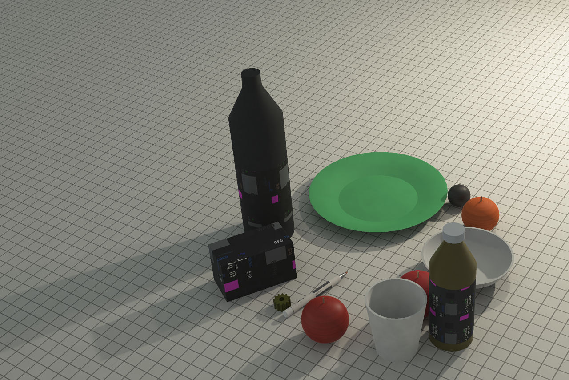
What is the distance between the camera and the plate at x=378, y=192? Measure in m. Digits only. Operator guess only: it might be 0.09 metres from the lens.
1.63
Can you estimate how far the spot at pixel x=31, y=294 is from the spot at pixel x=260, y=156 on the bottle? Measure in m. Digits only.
0.45
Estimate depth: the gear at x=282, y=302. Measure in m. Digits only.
1.4
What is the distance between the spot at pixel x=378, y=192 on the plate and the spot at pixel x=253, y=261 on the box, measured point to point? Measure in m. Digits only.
0.33
